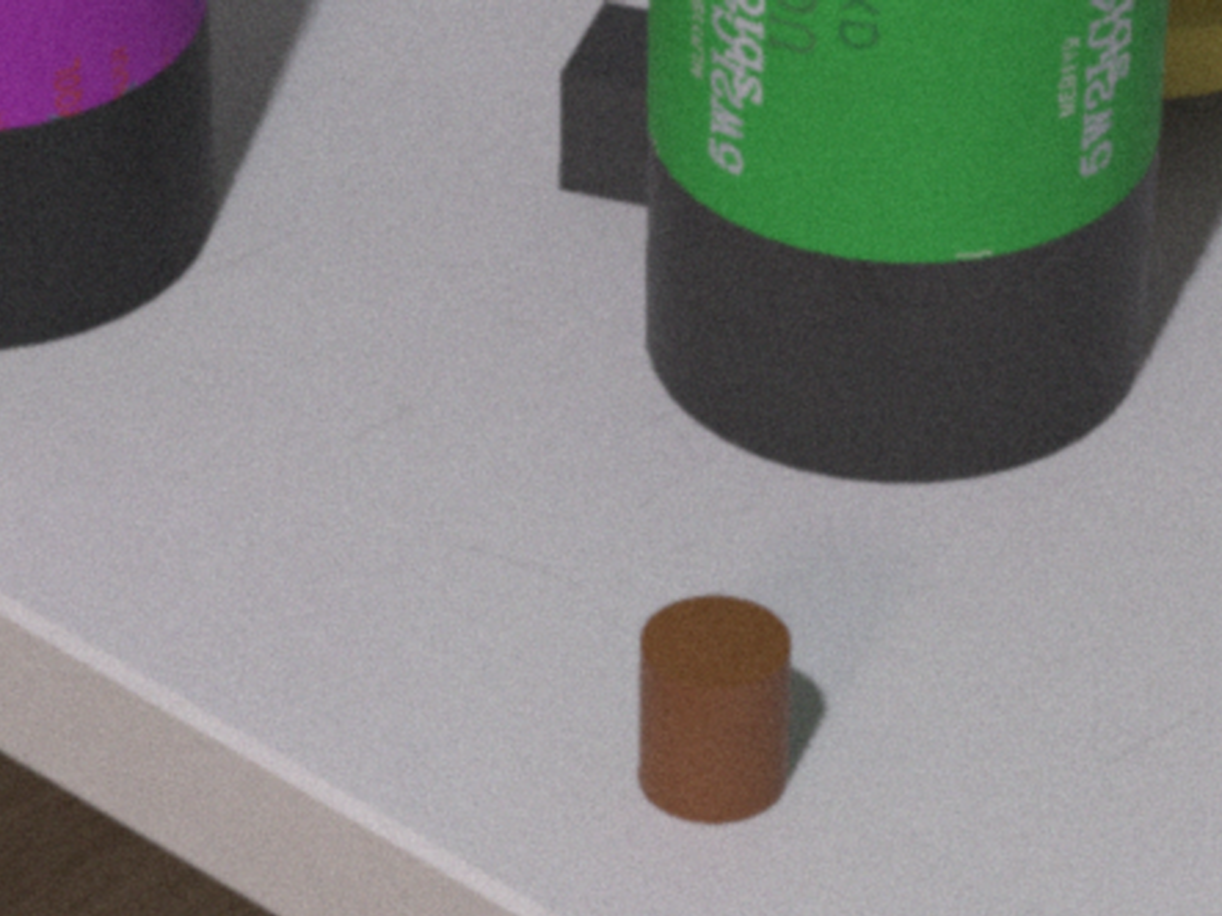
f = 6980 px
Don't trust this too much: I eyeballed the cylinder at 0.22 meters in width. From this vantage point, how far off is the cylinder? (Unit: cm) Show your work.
Physical span: about 2.0 cm
Edge pixels: (641, 710), (787, 710)
Span in the image = 787 - 641 = 146 px
Depth = focal length * physical span / span in the image = 6980 * 2.0 / 146 = 95.6 cm
